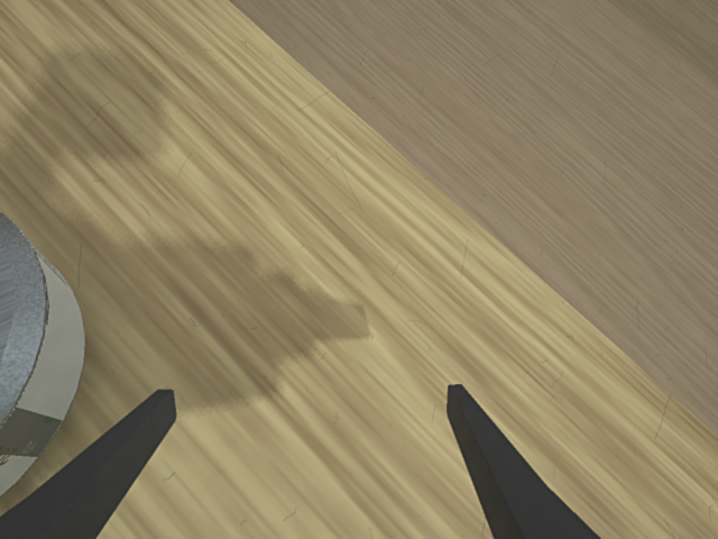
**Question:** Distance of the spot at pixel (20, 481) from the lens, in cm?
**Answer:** 10.2

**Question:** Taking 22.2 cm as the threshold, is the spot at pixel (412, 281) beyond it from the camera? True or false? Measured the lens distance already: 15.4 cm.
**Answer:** False

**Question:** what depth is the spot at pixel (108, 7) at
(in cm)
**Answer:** 17.6

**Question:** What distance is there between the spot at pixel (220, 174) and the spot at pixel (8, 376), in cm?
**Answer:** 9.3

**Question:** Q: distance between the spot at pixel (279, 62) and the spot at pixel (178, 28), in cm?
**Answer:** 4.5

